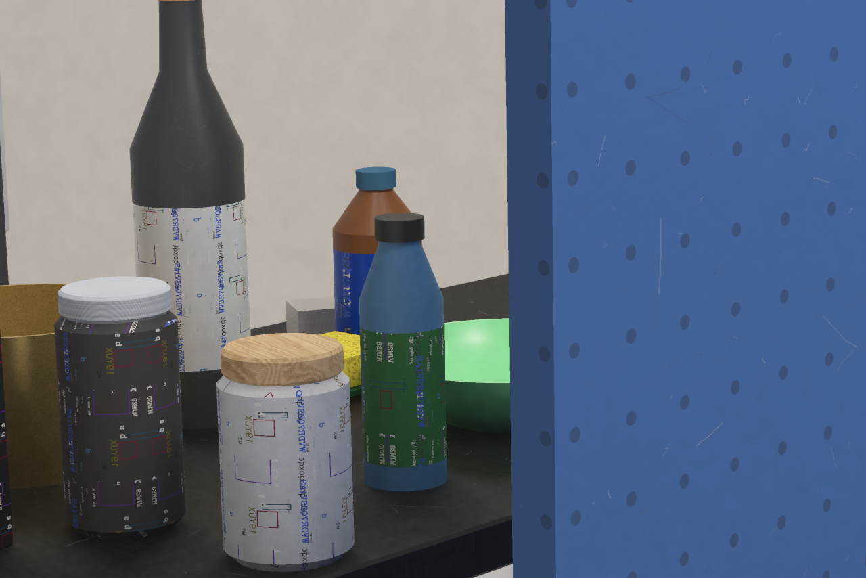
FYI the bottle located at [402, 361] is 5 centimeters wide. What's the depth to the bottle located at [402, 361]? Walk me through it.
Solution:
Actual span ≈ 5.0 cm (from the question)
Edges: (360, 353), (444, 350)
Apparent span = √((444 - 360)² + (353 - 350)²) = 84 px
Focal length ≈ 2170 px
Distance from the camera = focal length × actual span / apparent span = 2170 × 5.0 / 84 = 129.2 cm
